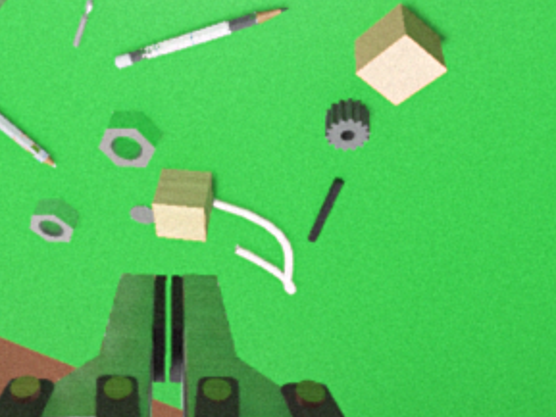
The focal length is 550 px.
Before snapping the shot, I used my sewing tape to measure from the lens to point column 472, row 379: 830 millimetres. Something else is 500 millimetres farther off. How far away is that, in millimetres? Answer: 1330 millimetres
